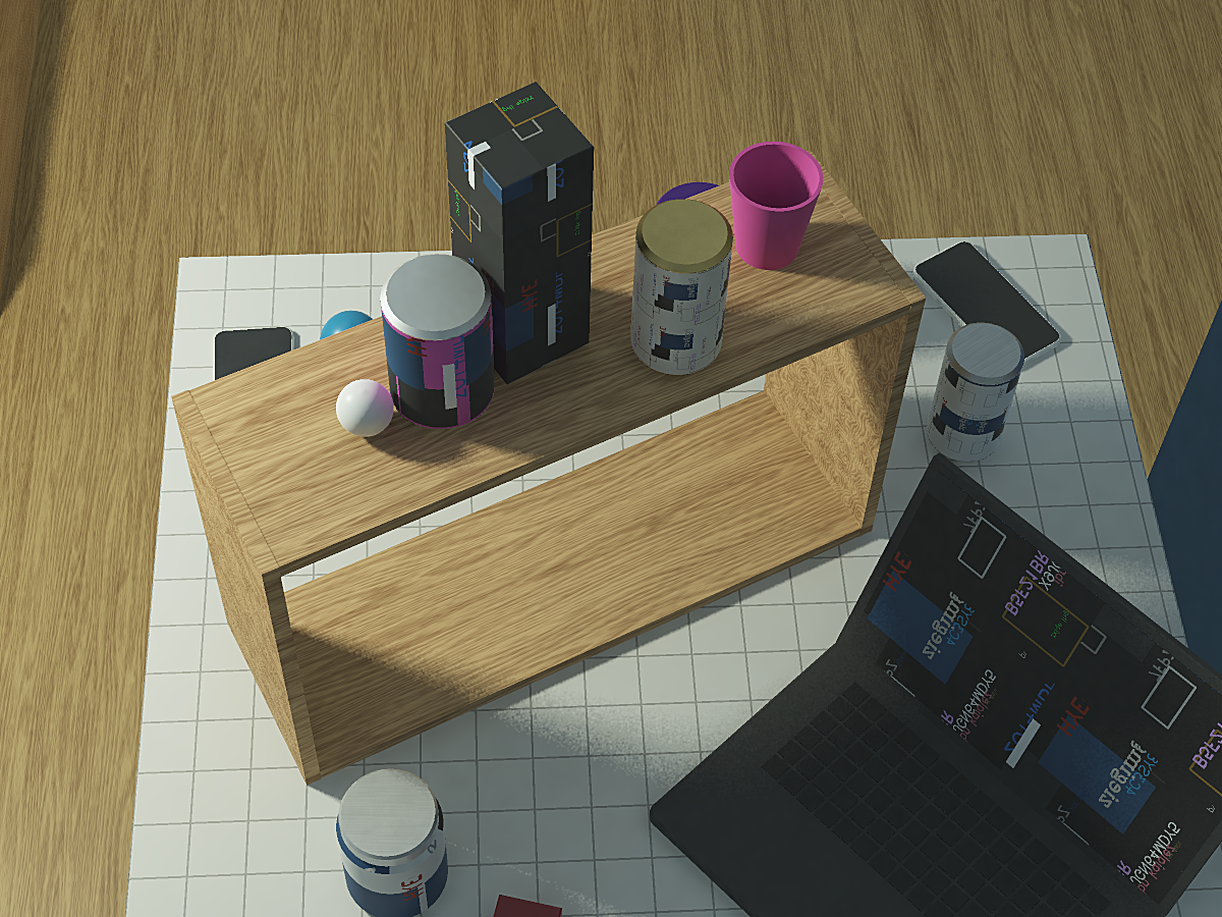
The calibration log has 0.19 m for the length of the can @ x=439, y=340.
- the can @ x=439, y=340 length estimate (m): 0.19
